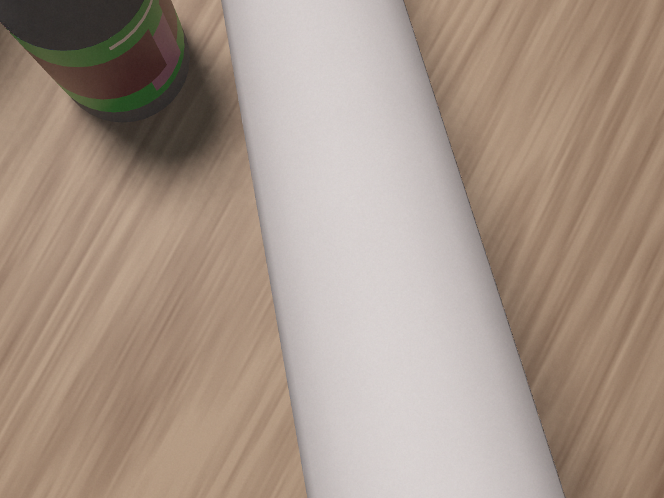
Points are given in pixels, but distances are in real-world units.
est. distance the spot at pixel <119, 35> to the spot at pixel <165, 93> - 6.9 centimetres
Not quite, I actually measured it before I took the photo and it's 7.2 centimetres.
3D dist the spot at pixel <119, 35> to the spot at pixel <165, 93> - 7.2 centimetres
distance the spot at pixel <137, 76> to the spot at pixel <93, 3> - 6.2 centimetres
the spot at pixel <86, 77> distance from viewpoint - 32.3 centimetres
